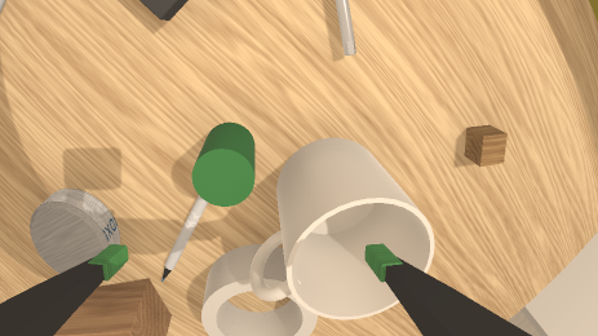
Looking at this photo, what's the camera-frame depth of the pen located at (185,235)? Approx. 285 mm
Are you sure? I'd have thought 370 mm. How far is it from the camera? Approx. 285 mm
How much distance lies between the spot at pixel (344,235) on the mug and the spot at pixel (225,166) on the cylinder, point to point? Approx. 139 mm
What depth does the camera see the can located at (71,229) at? Approx. 244 mm
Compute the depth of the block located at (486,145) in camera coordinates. Approx. 266 mm
